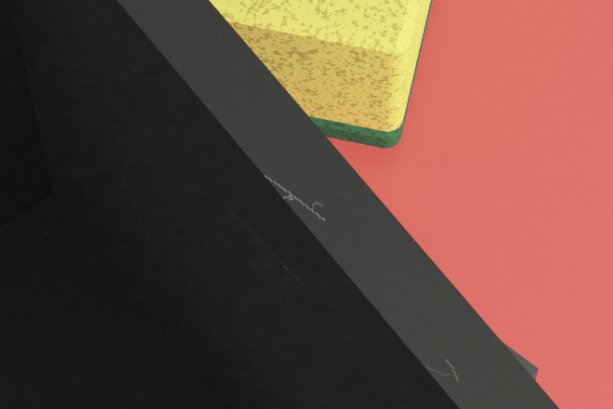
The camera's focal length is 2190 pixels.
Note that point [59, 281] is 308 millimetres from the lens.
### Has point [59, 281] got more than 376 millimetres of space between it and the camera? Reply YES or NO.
NO

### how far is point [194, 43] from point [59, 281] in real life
92 millimetres

